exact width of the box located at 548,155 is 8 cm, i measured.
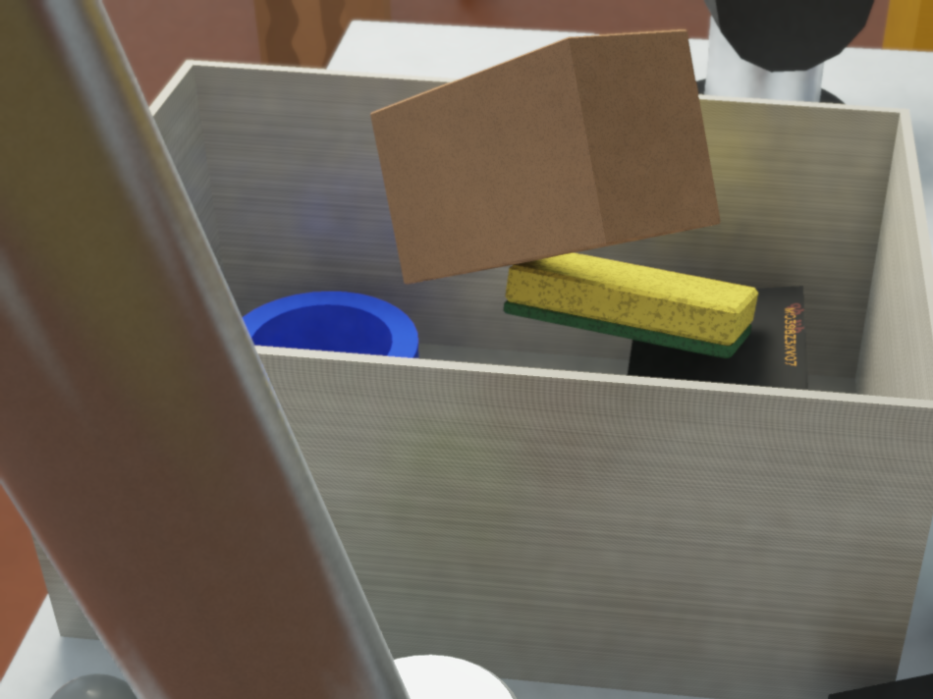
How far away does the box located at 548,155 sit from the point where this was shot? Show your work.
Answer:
Physical size ~ 8.0 cm, as given
Edges: (525, 53), (564, 253)
Size in pixels = sqrt((564 - 525)**2 + (253 - 53)**2) = 204 px
Focal length ~ 1460 px
Depth = focal length * physical size / size in pixels = 1460 * 8.0 / 204 = 57.3 cm
